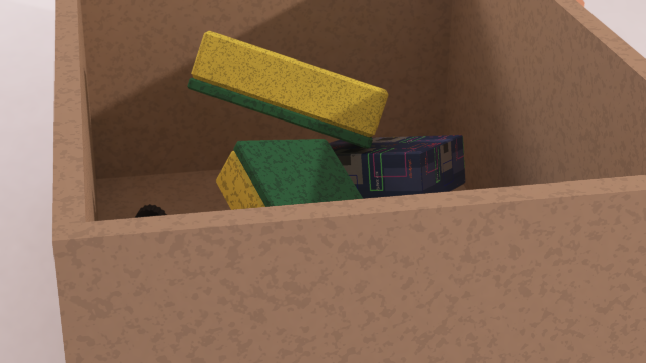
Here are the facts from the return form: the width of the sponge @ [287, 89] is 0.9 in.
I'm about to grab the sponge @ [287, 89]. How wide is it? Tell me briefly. 0.9 in wide.
